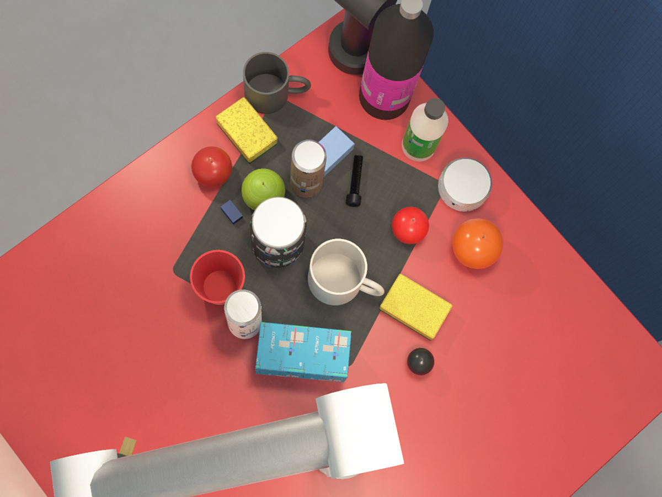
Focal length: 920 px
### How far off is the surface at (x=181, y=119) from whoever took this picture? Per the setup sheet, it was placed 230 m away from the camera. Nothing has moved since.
Roughly 228.4 cm. The 230 m figure must have the wrong number or unit.

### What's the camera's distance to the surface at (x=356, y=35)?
147.4 cm

